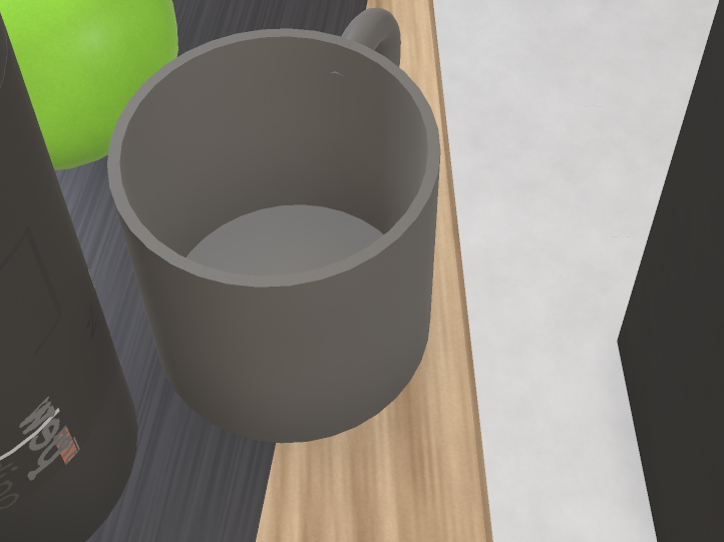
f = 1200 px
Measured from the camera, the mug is 14.6 in away.
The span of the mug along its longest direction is 4.4 in.
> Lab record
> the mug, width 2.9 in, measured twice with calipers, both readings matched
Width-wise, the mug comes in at 2.9 in.
